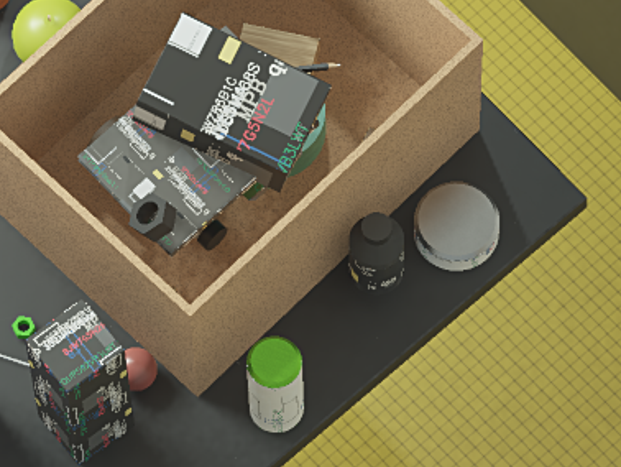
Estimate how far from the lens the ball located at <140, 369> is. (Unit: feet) around 16.6 feet
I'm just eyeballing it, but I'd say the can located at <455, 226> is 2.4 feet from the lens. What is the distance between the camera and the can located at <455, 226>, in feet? around 16.8 feet
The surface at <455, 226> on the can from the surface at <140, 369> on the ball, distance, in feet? around 1.1 feet
